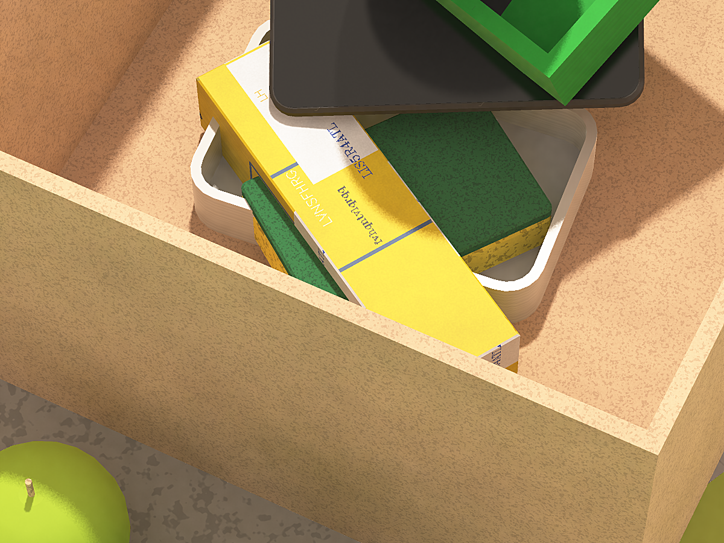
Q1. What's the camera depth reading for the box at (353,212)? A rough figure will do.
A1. About 1.1 m

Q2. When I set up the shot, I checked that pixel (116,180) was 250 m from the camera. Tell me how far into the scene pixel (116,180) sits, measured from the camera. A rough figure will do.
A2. I think there's been a mix-up: it looks like 1.16 m, not 250 m.

